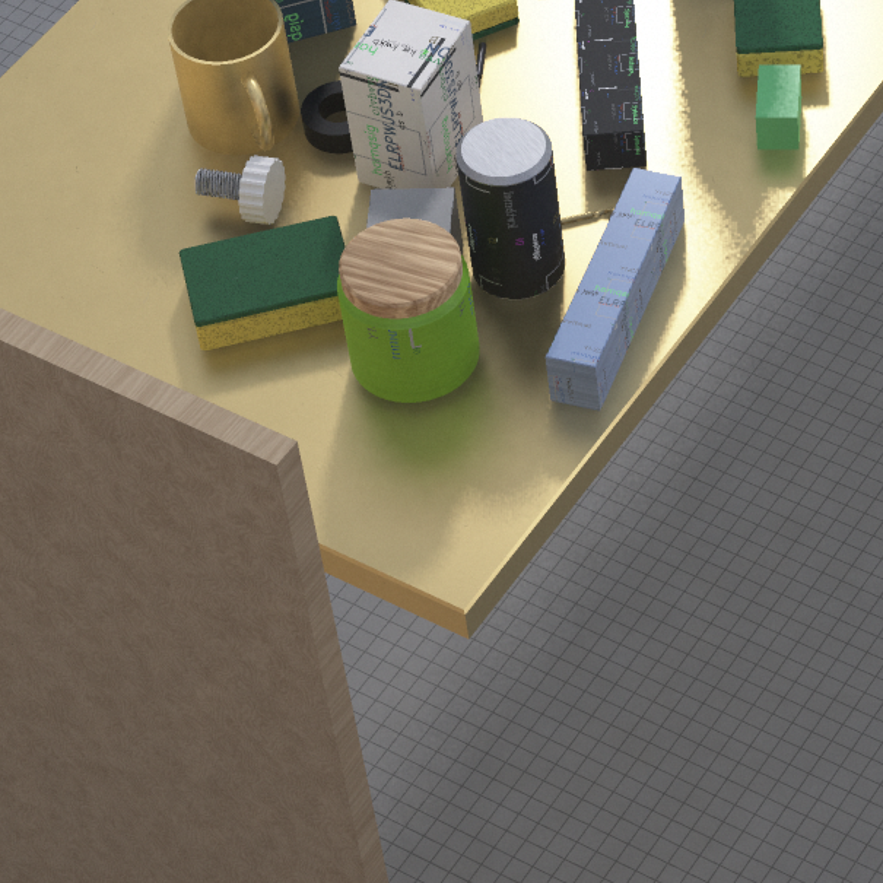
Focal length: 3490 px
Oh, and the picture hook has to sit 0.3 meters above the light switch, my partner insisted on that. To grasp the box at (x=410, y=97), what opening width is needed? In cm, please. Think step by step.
Depth ≈ 248.5 cm
Opposite edges: (345, 103), (478, 85)
Apparent size = sqrt((478 - 345)^2 + (103 - 85)^2) = 134 px
Actual size = depth * apparent size / focal length = 248.5 * 134 / 3490 = 9.5 cm
